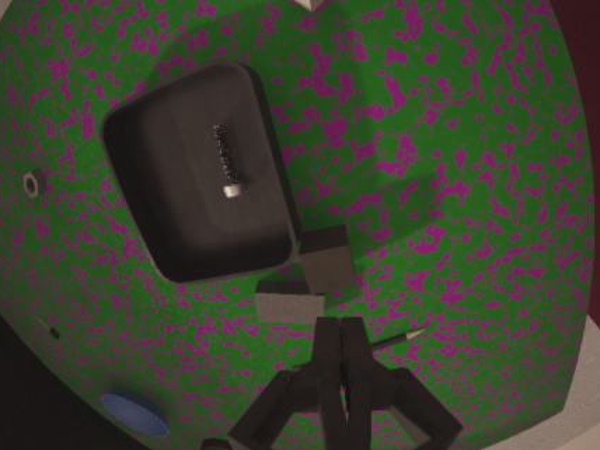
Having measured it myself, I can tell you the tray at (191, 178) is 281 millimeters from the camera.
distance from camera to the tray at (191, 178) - 281 millimeters
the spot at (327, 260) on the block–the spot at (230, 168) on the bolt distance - 119 millimeters
